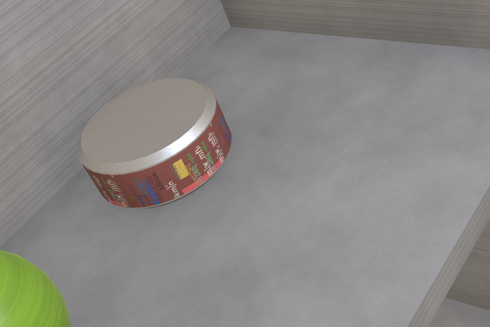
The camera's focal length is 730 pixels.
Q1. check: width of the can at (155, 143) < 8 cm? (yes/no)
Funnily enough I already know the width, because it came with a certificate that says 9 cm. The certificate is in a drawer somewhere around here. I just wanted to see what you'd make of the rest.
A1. no

